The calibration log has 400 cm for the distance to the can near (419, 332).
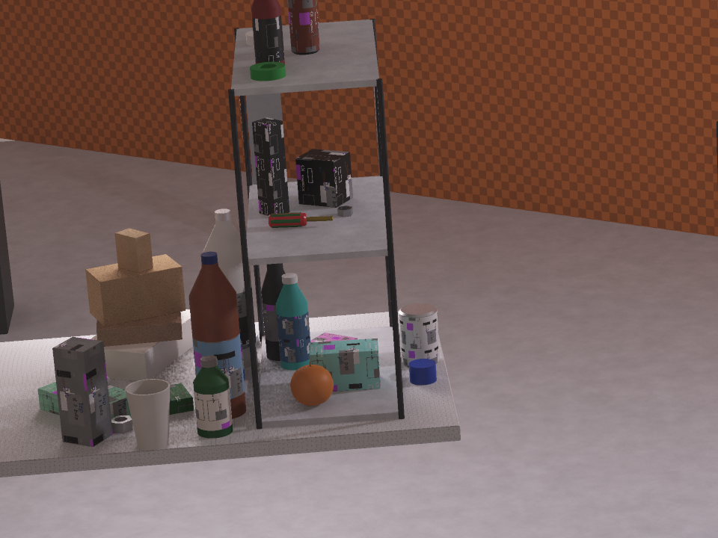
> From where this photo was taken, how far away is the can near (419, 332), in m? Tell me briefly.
The z-distance from the camera to the can near (419, 332) is 4 meters.
